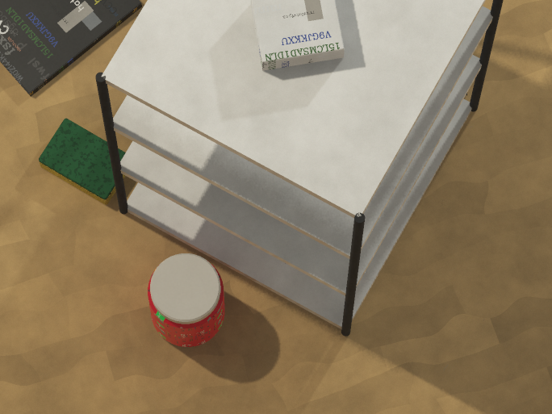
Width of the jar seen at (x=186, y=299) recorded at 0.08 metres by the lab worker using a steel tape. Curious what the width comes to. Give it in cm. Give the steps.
Actual size ≈ 8.0 cm (given)
No estimate is needed, so the answer is 8.0 cm.
